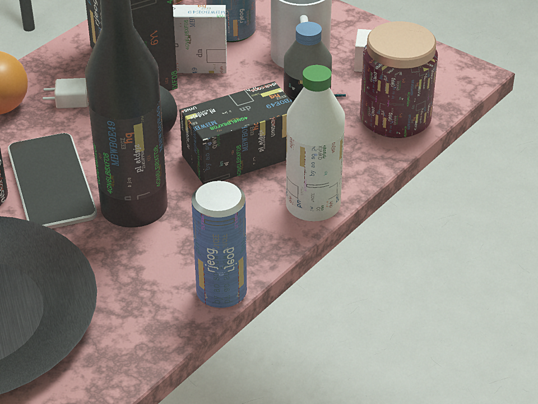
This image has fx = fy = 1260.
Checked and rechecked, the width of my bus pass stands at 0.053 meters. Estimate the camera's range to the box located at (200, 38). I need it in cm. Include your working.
Actual size ≈ 6.4 cm
Endpoints: (175, 39), (226, 39)
Size in the image = 226 − 175 = 51 px
Distance = focal length × actual size / size in the image = 1260 × 6.4 / 51 = 158.1 cm
